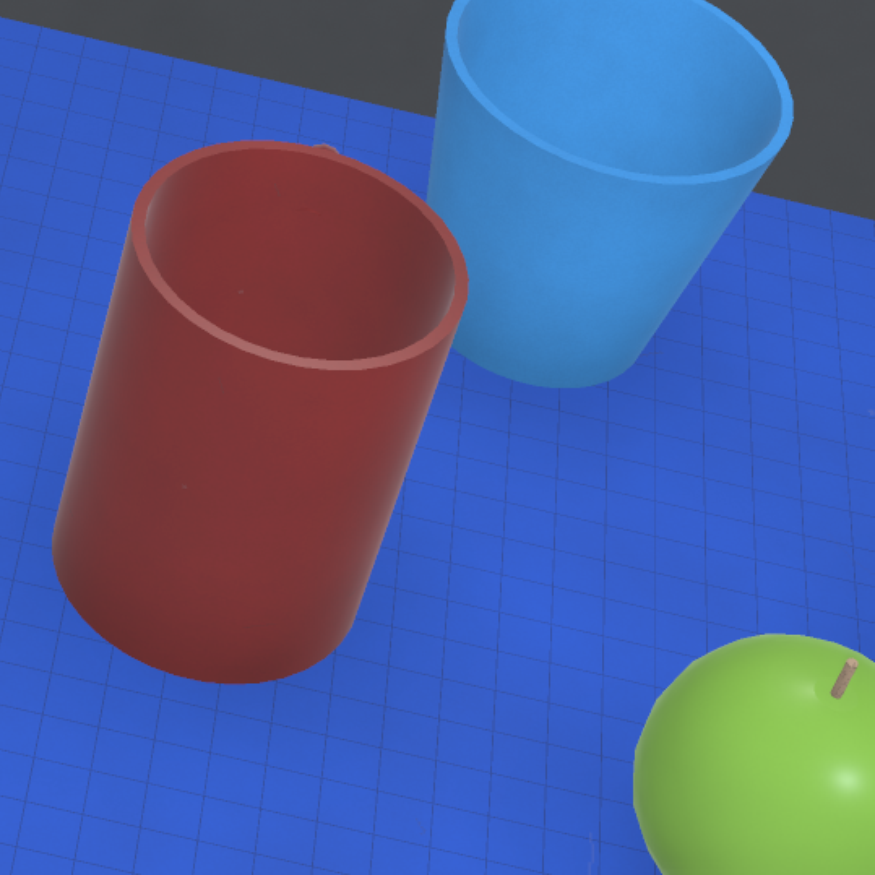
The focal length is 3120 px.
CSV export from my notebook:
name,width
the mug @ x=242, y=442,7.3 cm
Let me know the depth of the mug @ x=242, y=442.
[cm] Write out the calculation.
Physical span ~ 7.3 cm, as given
Opposite edges: (96, 355), (407, 465)
Span in the image = sqrt((407 - 96)**2 + (465 - 355)**2) = 330 px
Distance = focal length * physical span / span in the image = 3120 * 7.3 / 330 = 69.0 cm
